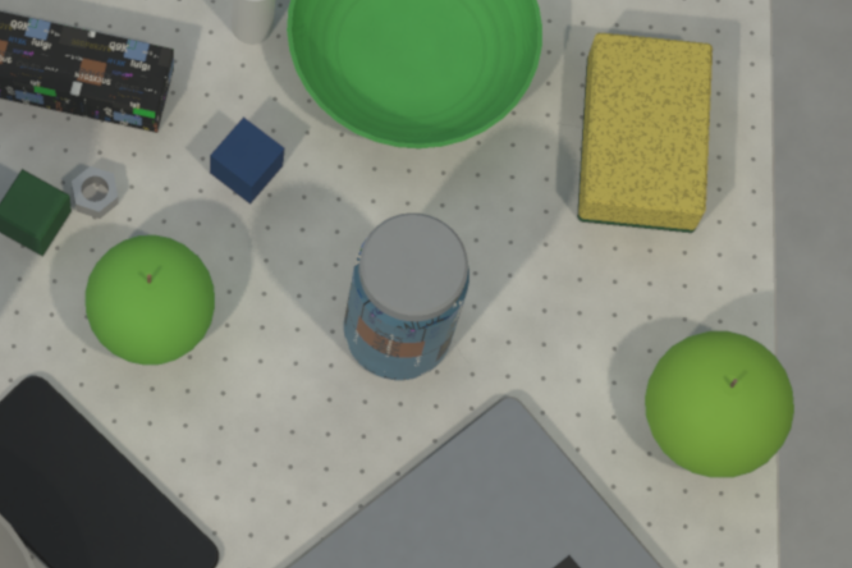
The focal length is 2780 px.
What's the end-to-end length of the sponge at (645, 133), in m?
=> 0.12 m.
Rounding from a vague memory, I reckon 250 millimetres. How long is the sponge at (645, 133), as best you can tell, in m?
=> 0.12 m.
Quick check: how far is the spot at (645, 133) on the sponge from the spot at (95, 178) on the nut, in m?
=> 0.33 m.
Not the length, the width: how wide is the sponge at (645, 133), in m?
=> 0.07 m.
